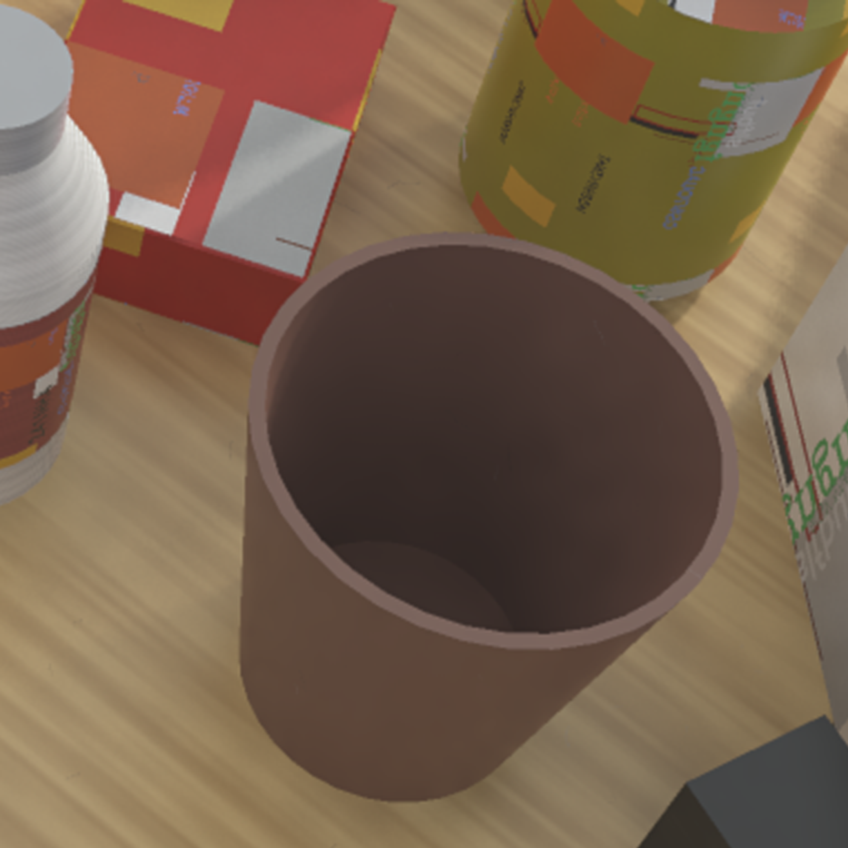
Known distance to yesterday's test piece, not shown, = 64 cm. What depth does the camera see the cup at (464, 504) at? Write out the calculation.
Real span ≈ 10.8 cm
Edge pixels: (241, 670), (645, 302)
Span in pixels = √((645 - 241)² + (670 - 302)²) = 546 px
Focal length ≈ 2390 px
Distance from the camera = focal length · real span / span in pixels = 2390 · 10.8 / 546 = 47.3 cm
